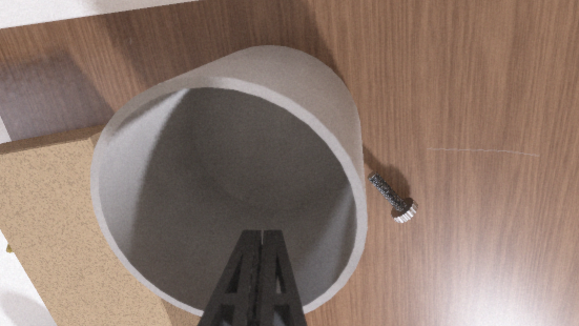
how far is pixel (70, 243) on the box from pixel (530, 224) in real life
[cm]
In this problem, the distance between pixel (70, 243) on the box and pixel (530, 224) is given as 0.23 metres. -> 23 centimeters
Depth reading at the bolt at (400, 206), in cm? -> 17 centimeters
